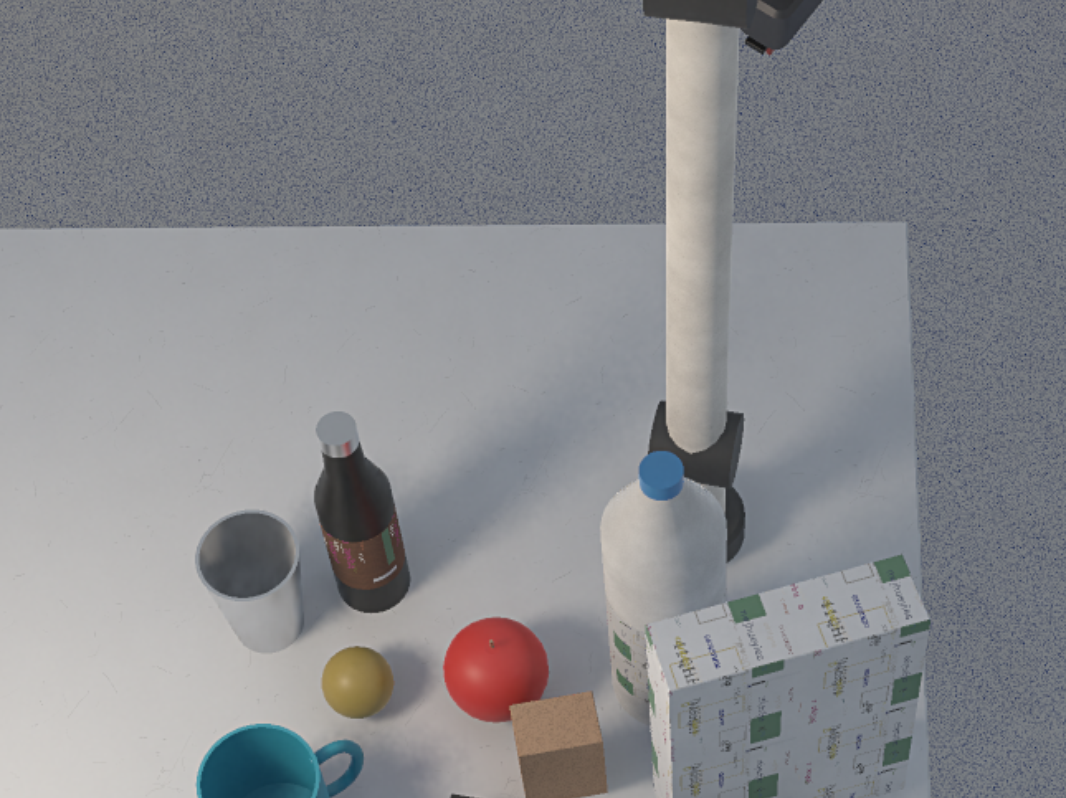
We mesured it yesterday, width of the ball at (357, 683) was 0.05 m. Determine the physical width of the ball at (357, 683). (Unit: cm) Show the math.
Real span ≈ 5.0 cm (as stated)
So the width is 5.0 cm.
